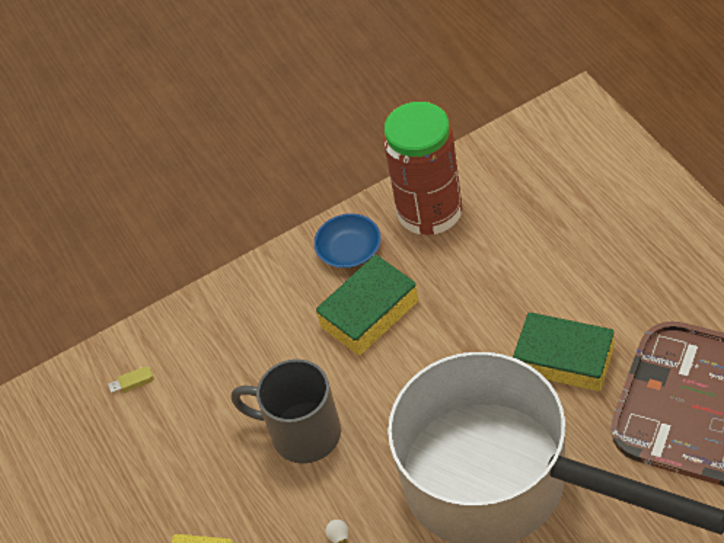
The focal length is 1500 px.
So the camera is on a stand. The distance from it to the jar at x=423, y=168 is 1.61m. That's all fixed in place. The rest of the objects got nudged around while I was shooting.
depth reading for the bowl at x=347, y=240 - 1.72m.
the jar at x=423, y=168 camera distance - 1.61m.
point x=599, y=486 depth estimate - 1.38m.
